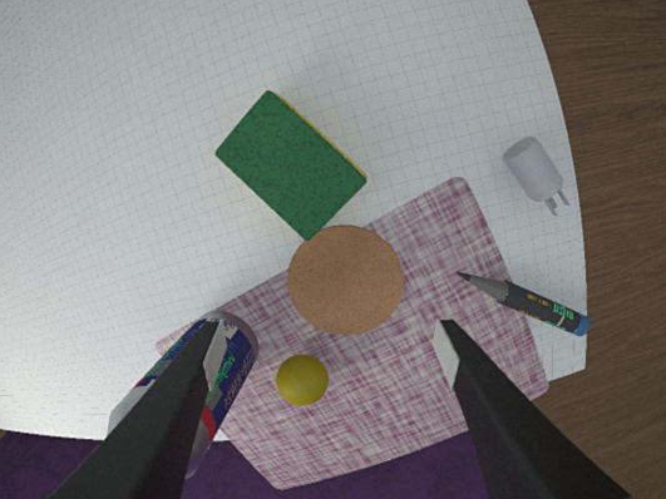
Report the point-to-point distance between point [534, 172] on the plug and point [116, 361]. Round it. My estimate is 43cm.
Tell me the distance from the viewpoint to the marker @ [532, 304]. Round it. Its depth is about 26cm.
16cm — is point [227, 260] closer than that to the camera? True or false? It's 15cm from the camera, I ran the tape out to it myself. true
